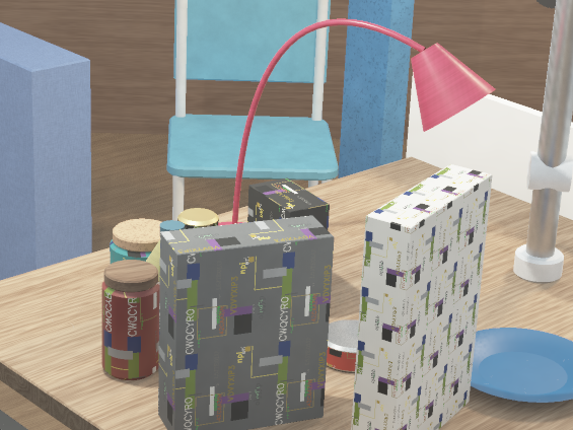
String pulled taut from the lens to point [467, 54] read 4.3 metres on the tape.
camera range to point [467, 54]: 4.3 metres.
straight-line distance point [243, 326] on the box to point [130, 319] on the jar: 0.14 metres.
